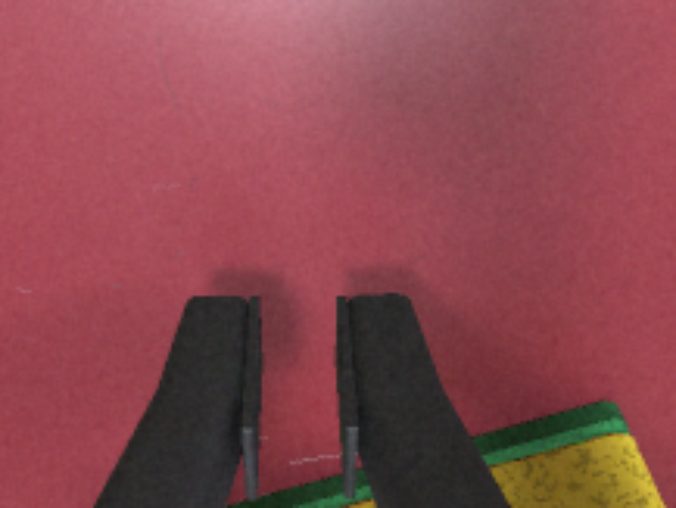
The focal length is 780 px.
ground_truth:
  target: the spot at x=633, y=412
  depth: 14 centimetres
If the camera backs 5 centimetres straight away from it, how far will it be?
Going by the figure you gave, it's 19 centimetres.
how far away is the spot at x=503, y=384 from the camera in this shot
The depth is 13.4 centimetres.
